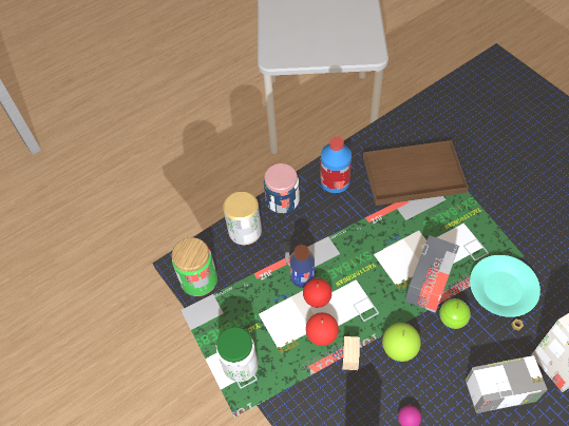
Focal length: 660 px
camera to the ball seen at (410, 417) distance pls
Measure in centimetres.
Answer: 119.5 cm
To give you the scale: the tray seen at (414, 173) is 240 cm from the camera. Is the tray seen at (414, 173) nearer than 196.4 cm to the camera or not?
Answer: no
